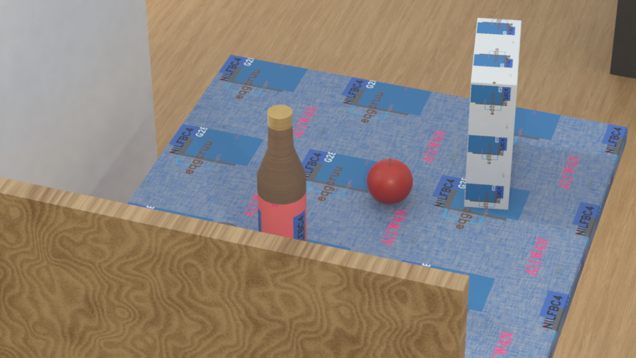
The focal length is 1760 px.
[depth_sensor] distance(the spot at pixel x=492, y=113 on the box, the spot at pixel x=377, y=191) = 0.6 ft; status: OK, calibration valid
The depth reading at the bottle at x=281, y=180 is 6.7 ft.
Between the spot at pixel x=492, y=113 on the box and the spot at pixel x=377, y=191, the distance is 0.6 ft.
